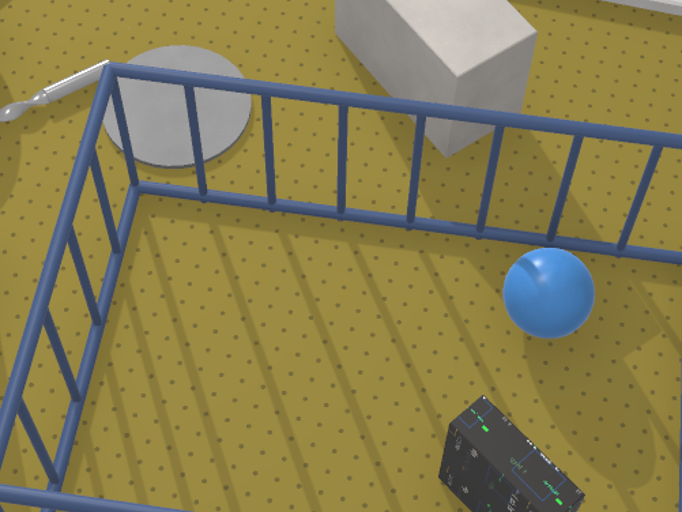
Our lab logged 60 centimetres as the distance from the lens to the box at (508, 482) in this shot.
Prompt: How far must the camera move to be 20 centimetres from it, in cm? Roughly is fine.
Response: 40 centimetres.

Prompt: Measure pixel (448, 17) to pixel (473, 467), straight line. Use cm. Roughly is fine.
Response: Roughly 24 centimetres.

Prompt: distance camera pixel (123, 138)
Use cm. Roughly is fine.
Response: Roughly 71 centimetres.

